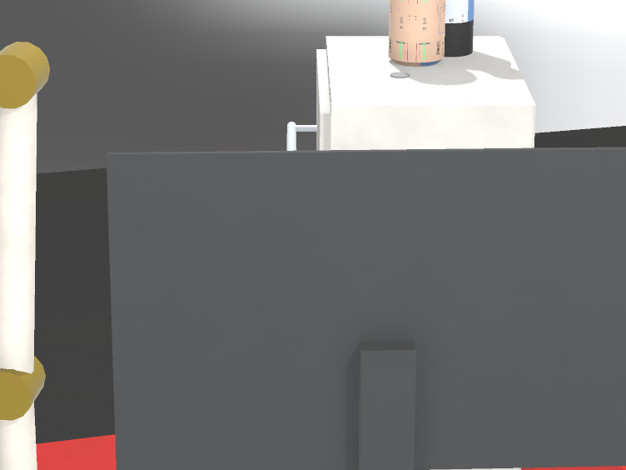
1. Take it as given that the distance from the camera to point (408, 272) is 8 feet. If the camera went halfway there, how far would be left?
4 feet.
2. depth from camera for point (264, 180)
About 7.8 feet.
